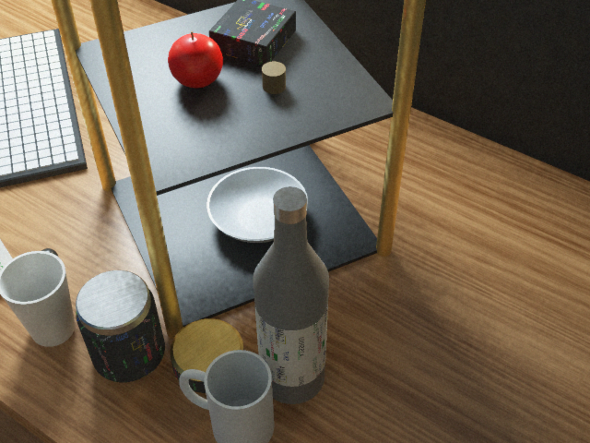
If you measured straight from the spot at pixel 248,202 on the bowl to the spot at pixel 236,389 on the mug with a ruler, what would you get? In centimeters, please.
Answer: about 30.3 cm
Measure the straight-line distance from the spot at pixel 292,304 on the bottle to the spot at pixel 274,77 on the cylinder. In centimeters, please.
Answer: about 26.4 cm
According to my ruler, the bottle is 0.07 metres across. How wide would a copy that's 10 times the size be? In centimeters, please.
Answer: 70 cm
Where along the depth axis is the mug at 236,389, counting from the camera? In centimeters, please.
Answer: about 84.7 cm
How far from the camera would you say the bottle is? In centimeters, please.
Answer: about 72.7 cm
